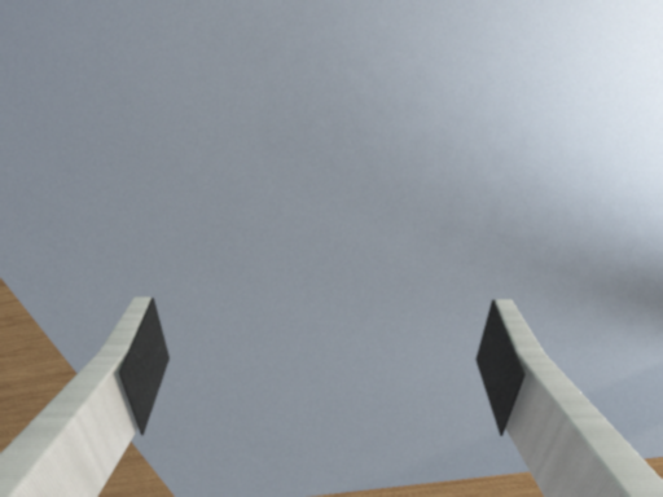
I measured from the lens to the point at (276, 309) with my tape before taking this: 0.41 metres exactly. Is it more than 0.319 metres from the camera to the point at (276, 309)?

yes

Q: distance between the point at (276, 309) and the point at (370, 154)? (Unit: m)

0.159 metres

